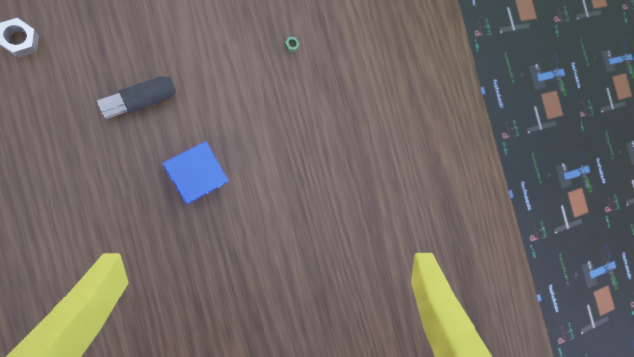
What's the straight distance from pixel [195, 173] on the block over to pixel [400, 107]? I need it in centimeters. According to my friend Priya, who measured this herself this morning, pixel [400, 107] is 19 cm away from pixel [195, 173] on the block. 19 cm
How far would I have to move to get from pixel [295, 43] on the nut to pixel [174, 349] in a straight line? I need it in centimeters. 25 cm
